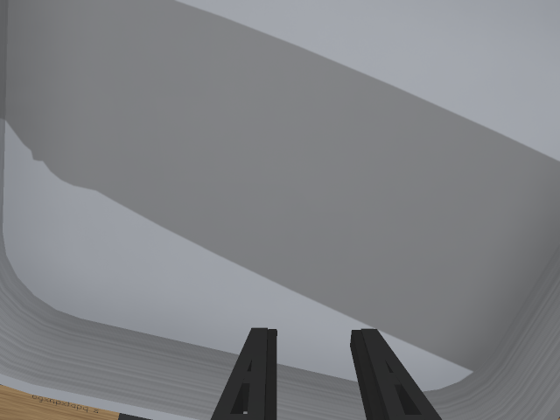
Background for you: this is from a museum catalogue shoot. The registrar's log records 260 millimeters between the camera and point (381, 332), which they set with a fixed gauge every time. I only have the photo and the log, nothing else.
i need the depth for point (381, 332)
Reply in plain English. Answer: 260 millimeters.
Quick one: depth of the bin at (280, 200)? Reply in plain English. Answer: That's 227 millimeters.
